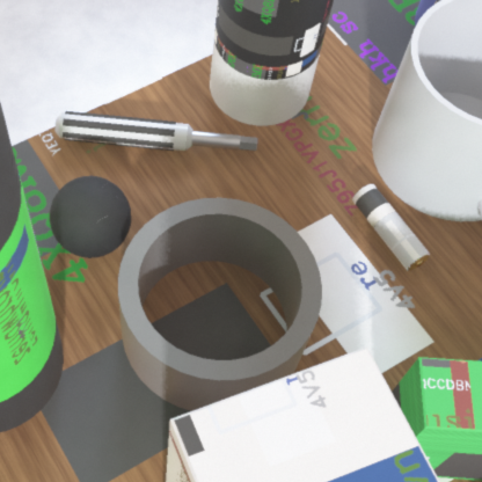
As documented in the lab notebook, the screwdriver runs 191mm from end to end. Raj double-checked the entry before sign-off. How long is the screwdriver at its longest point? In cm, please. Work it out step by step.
Physical size ~ 19.1 cm, as given
Answer: 19.1 cm
